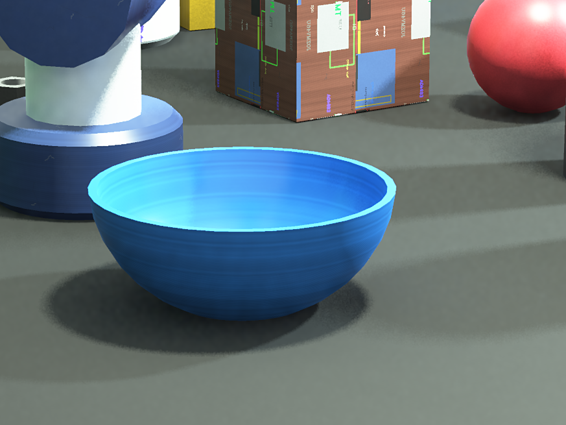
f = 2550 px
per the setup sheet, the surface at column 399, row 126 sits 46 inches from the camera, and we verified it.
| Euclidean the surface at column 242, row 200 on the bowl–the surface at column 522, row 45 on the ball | 9 inches |
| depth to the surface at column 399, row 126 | 46 inches |
